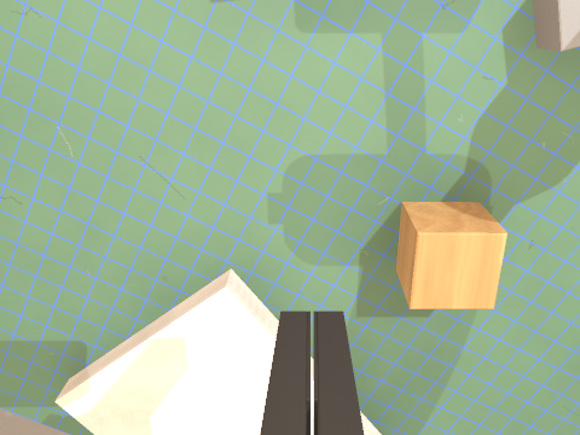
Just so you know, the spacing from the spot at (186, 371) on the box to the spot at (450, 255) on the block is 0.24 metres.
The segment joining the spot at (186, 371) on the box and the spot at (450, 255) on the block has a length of 0.24 metres.
